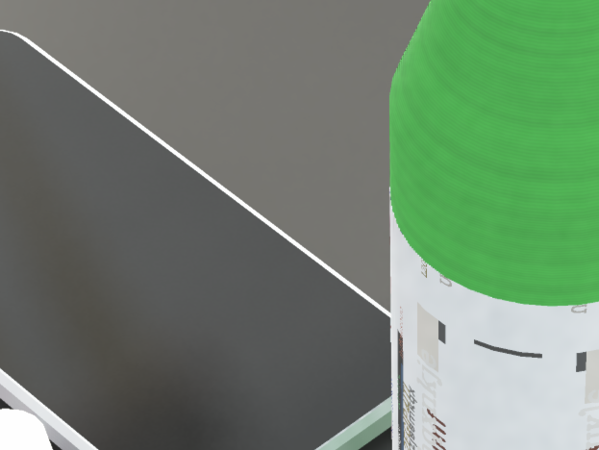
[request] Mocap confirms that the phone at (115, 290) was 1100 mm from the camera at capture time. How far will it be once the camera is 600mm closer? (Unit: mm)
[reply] 500mm
